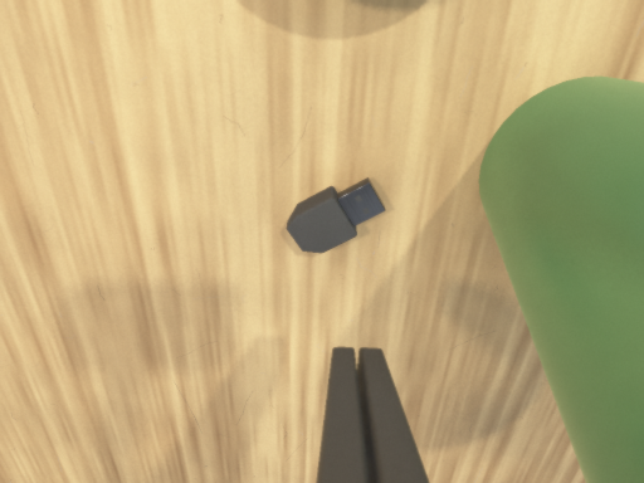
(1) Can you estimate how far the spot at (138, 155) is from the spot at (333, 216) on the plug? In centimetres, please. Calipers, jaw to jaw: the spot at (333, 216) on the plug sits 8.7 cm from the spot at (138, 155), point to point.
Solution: 8.7 cm, going by the figure you gave.
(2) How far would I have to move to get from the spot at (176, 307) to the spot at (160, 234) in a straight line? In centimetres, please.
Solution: It comes to 4.4 cm.
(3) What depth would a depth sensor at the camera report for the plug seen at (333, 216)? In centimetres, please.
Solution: The camera is 19.3 cm from the plug seen at (333, 216).
